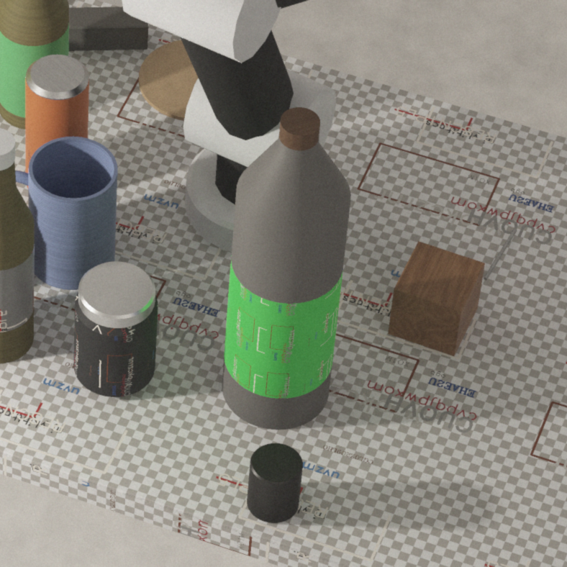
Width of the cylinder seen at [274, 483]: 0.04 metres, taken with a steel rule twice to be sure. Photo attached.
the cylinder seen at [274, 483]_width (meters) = 0.04
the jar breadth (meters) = 0.06
